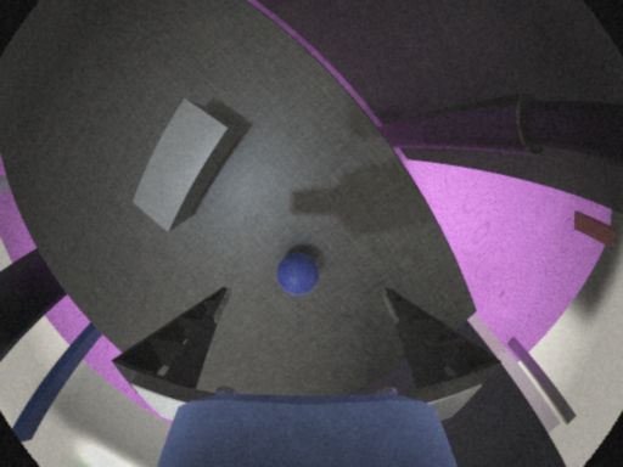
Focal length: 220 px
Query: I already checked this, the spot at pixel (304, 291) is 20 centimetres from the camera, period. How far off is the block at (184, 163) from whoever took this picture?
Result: 15.3 centimetres
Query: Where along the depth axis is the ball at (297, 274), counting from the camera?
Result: 19.3 centimetres
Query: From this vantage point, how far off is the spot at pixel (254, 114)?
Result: 18 centimetres
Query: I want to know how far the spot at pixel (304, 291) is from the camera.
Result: 20 centimetres
